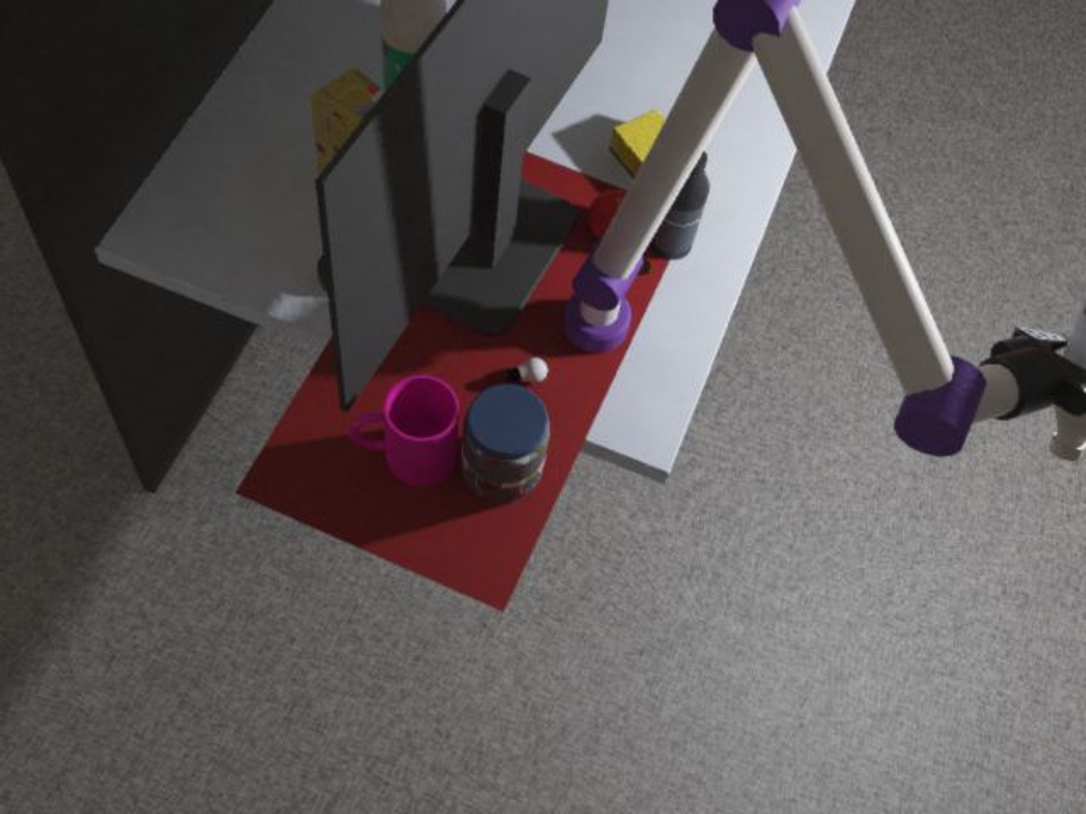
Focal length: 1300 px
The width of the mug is 0.1 m.
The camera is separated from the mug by 1.42 m.
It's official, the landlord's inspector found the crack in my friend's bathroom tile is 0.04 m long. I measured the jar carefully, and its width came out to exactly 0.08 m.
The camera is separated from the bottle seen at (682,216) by 1.38 m.
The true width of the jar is 0.08 m.
